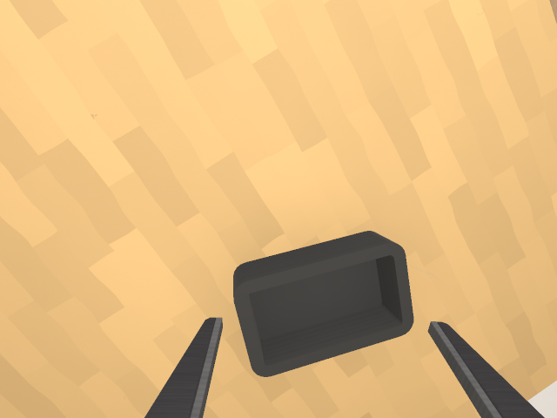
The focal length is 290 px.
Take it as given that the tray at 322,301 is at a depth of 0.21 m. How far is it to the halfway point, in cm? 10.5 cm
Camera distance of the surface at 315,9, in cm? approximately 17.9 cm
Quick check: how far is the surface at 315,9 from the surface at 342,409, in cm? approximately 29 cm
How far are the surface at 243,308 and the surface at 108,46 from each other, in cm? approximately 16.9 cm
